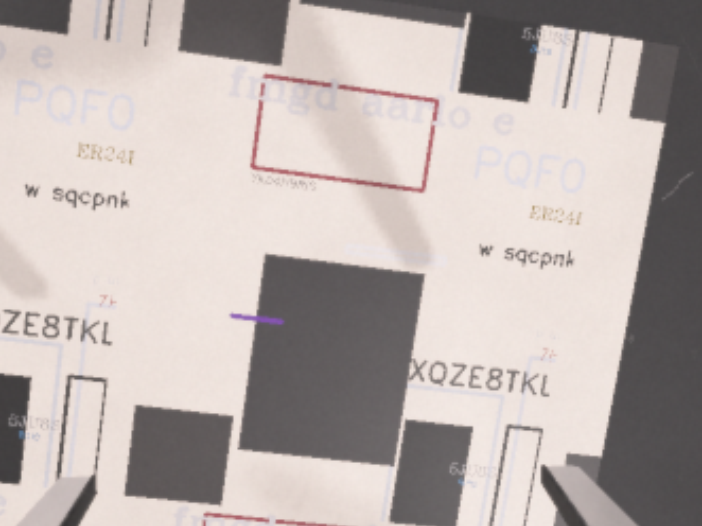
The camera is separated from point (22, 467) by 18.4cm.
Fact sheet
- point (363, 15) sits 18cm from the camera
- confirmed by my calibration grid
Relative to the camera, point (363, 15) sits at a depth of 18cm.
